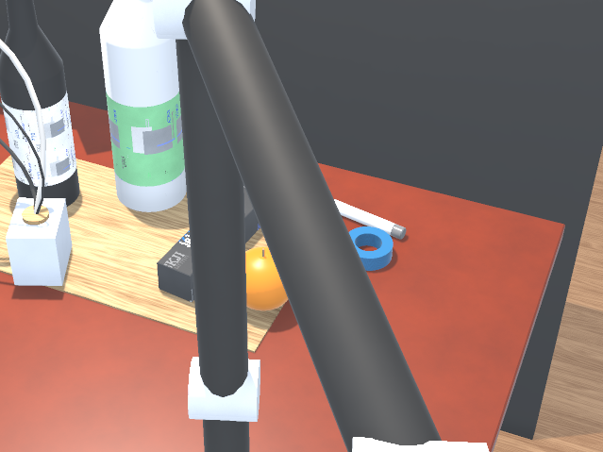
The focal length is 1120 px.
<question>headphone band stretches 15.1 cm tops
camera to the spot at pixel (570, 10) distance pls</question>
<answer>The camera is 151.4 cm from the spot at pixel (570, 10).</answer>
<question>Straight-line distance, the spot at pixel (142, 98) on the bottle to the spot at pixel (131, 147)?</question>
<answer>~7.3 cm</answer>
